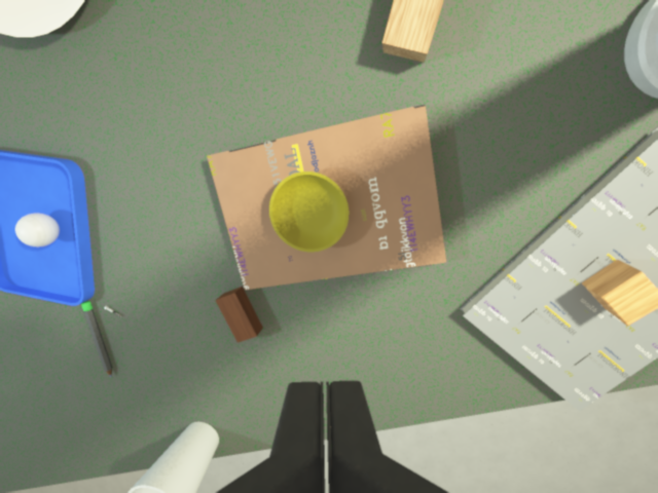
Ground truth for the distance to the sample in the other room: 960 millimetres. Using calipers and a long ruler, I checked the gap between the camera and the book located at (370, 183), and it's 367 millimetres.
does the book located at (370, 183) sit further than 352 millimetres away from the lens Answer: yes
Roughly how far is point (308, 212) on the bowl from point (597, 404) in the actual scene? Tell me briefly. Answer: It comes to 1673 millimetres.
